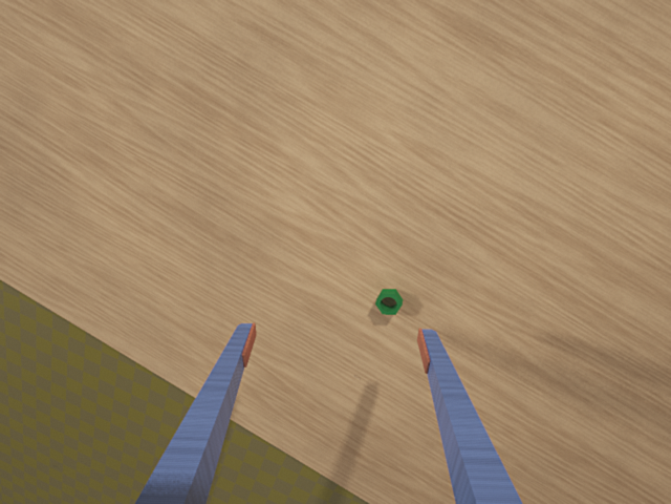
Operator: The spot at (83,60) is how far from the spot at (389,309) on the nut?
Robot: 16 cm.
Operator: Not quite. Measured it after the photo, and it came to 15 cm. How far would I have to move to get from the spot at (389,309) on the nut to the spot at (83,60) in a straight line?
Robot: 15 cm.
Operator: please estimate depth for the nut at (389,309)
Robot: 14.7 cm.
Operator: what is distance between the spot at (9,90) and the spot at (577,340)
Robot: 24.3 cm.
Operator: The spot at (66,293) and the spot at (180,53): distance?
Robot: 13.3 cm.
